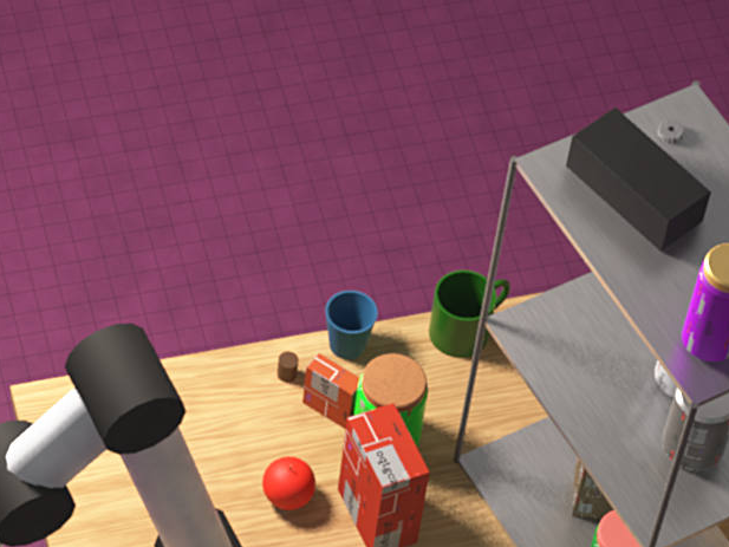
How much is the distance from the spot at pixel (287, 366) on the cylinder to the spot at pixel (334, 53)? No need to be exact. About 1.4 m apart.
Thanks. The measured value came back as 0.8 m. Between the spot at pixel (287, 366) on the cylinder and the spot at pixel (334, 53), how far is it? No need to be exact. Using the given value, 0.8 m.
